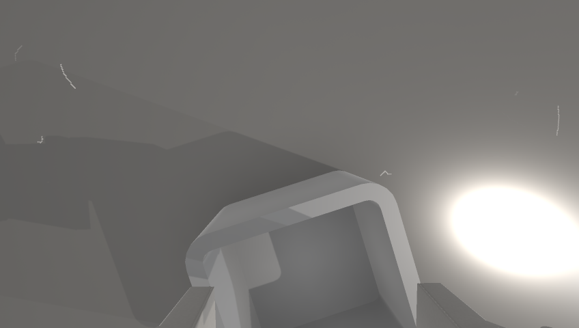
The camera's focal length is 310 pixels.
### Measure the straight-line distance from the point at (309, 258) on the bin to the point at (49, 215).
approximately 0.161 m

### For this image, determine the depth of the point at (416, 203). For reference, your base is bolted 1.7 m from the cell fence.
approximately 0.199 m

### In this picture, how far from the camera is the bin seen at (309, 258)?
approximately 0.195 m

